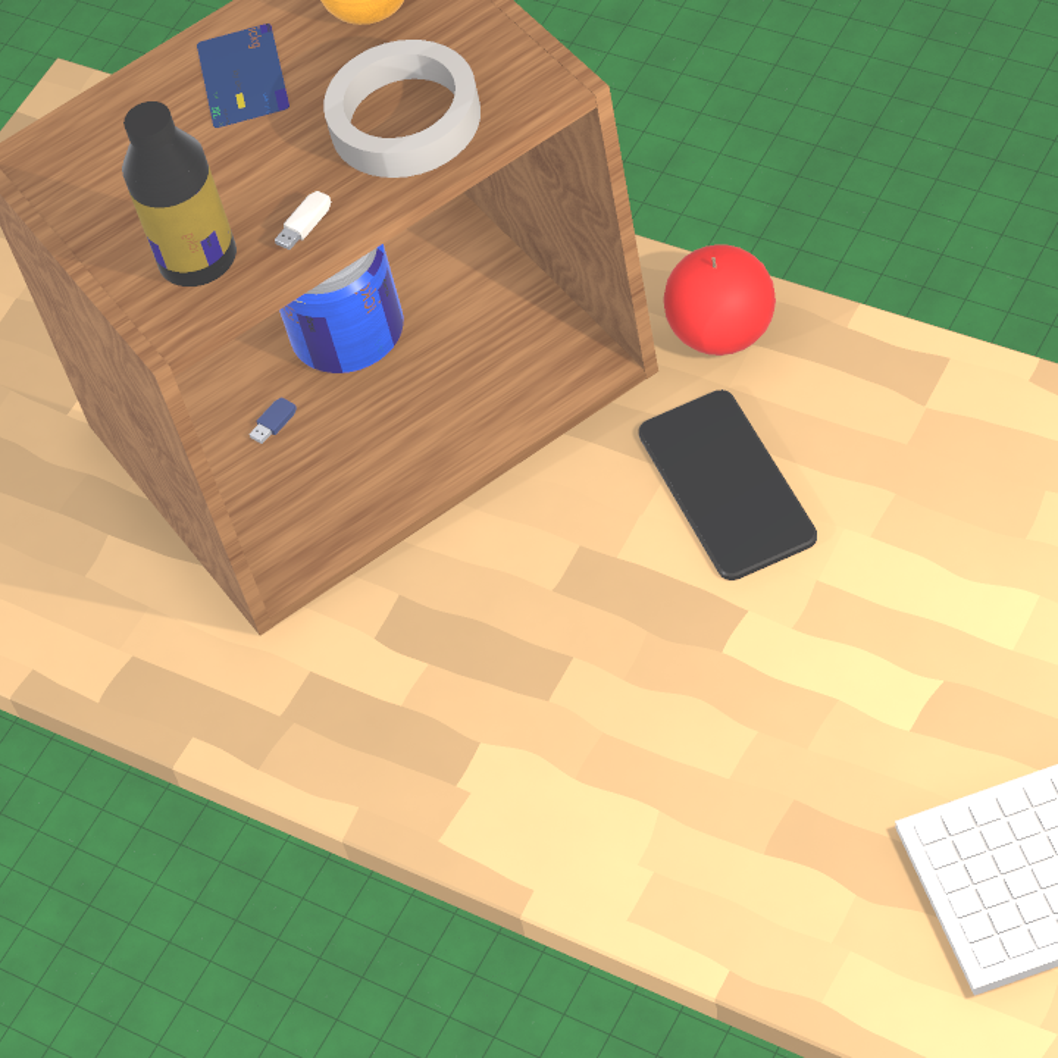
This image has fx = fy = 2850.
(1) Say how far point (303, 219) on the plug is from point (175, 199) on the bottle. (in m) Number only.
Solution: 0.11
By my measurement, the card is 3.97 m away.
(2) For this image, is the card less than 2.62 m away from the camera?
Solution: No.
